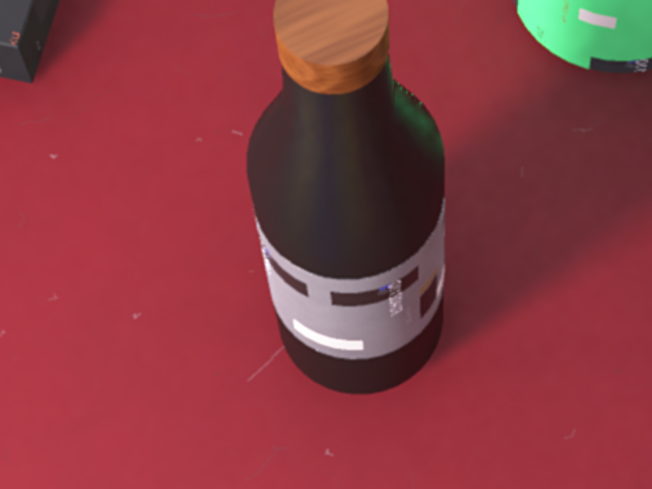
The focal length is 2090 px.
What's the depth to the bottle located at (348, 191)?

~600 mm

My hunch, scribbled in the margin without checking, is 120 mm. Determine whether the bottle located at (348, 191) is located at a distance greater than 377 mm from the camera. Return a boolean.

true

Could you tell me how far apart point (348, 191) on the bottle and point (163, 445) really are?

~180 mm

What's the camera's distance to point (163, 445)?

~744 mm

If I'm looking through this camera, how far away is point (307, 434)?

~743 mm

